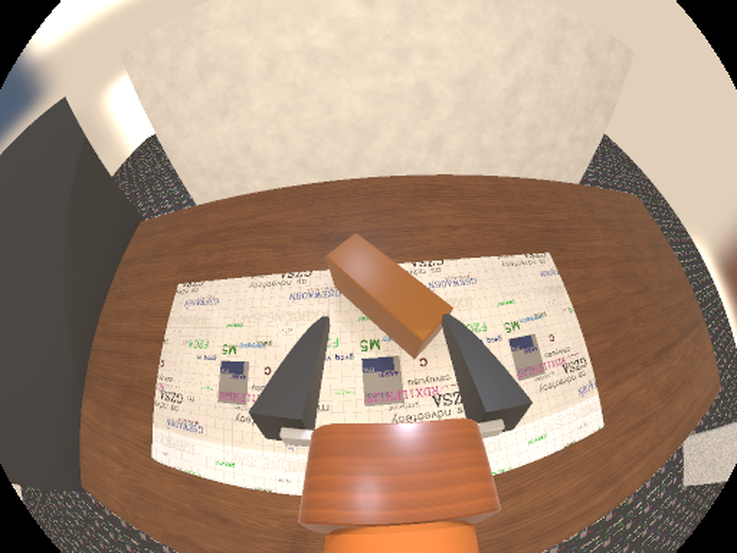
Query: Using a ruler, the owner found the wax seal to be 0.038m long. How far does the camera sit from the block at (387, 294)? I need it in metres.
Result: 0.245m
